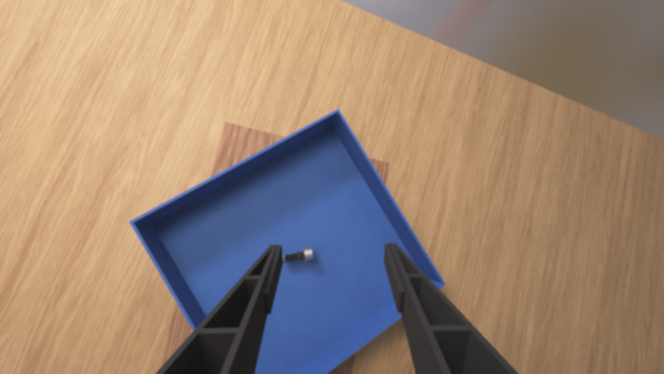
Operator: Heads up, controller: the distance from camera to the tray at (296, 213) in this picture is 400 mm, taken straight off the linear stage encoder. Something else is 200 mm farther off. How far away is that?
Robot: 600 mm
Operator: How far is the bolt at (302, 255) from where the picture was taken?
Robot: 383 mm
